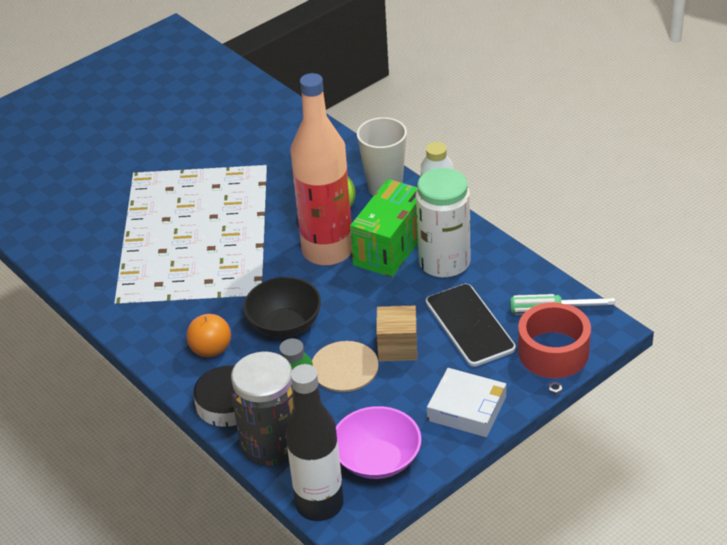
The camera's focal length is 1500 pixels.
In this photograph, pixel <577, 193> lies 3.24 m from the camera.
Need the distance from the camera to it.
It's 3.24 m away.
